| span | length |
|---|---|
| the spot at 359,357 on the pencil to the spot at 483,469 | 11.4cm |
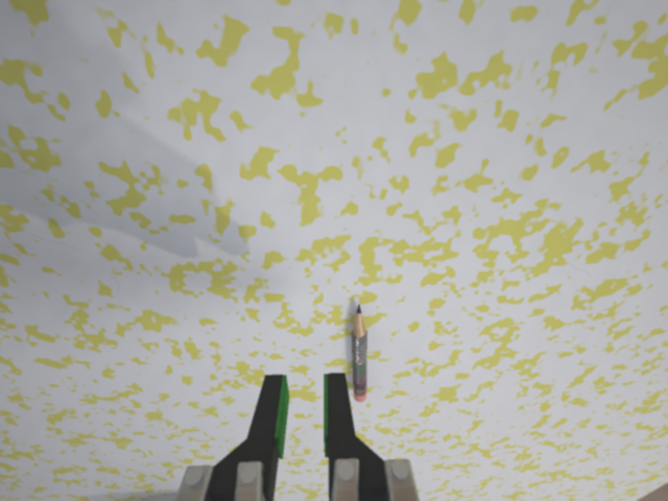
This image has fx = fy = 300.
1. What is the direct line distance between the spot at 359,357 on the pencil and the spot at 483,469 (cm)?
11.4
